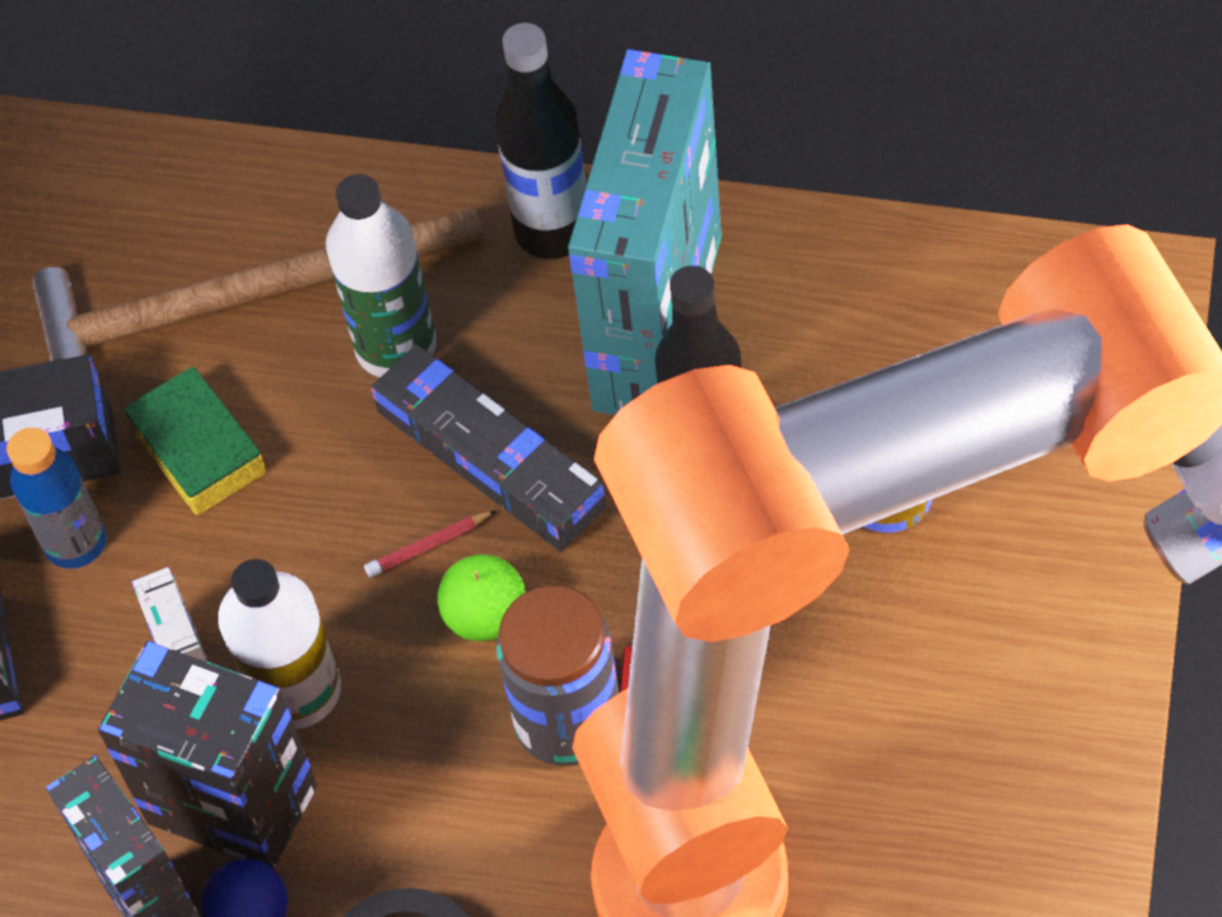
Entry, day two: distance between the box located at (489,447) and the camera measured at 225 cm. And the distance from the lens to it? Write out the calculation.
Distance from the camera = 225.0 cm, as given
There's nothing to calculate: the depth is 225.0 cm.
